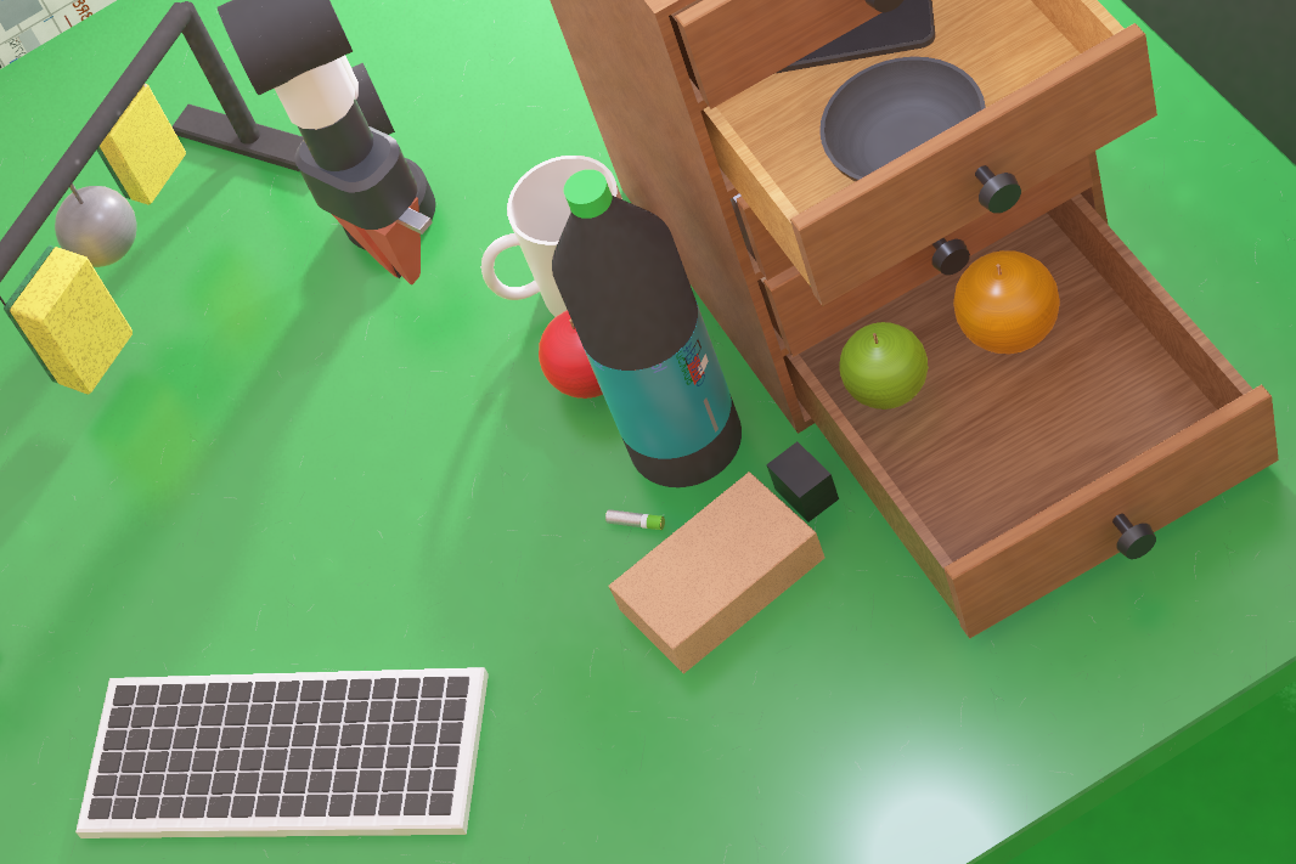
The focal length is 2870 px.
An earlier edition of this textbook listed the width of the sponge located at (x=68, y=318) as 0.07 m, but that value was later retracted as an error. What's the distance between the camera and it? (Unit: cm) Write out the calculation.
Real size ≈ 7.7 cm
Endpoints: (29, 346), (108, 293)
Apparent size = √((108 − 29)² + (346 − 293)²) = 95 px
Depth = focal length × real size ÷ apparent size = 2870 × 7.7 ÷ 95 = 232.6 cm
